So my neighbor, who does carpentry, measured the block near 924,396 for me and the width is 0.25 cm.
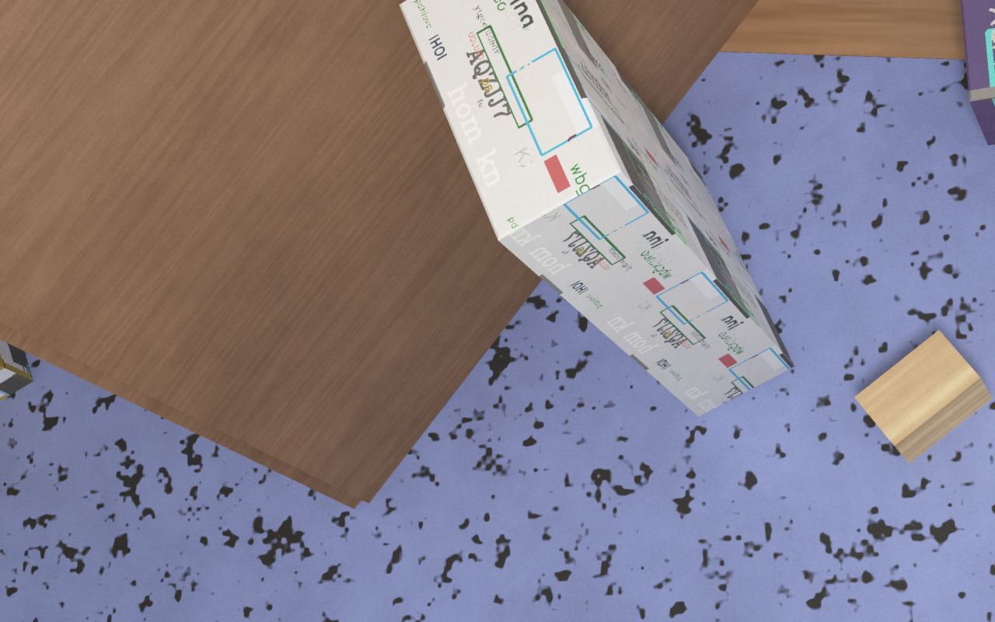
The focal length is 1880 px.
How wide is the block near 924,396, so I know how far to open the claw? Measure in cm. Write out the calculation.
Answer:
0.25 cm can't be right, so I'll go by the picture.
Depth ~ 62.0 cm
Endpoints: (882, 430), (967, 363)
Size in pixels = sqrt((967 - 882)**2 + (430 - 363)**2) = 108 px
True size = depth * size in pixels / focal length = 62.0 * 108 / 1880 = 3.6 cm
